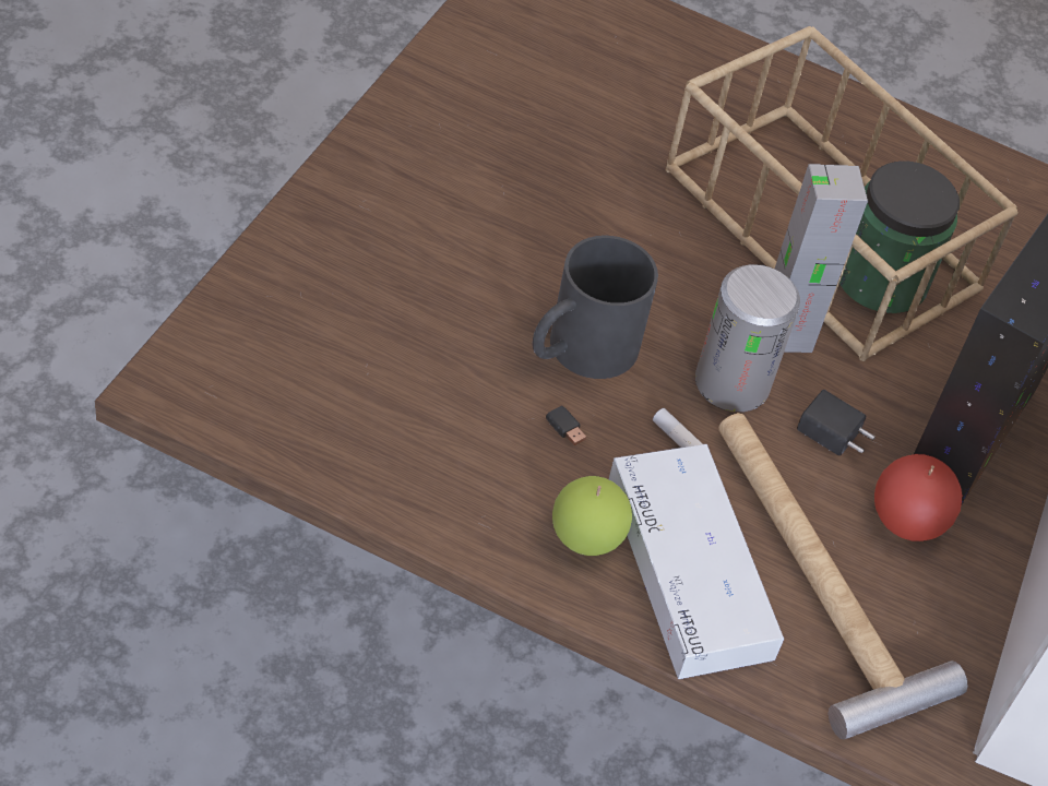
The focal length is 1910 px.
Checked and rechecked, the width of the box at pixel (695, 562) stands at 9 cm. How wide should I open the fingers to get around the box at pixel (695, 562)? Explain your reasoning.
Physical size = 9.0 cm (from the question)
There's nothing to calculate: the width is 9.0 cm.
